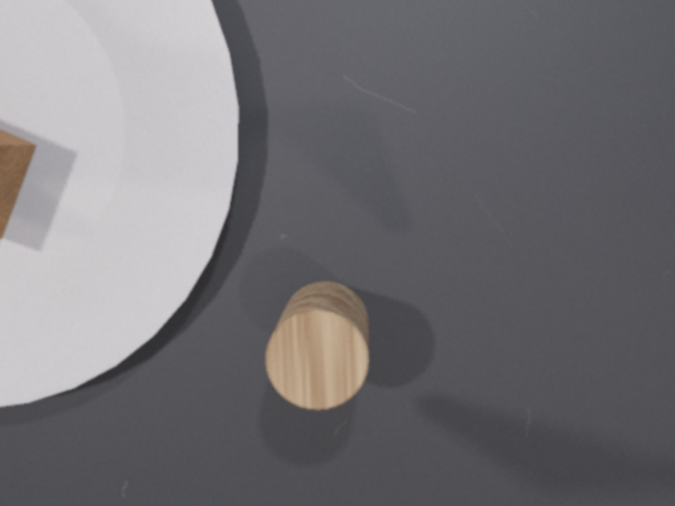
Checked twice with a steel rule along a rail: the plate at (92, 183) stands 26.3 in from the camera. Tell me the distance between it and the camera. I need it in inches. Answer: 26.3 in
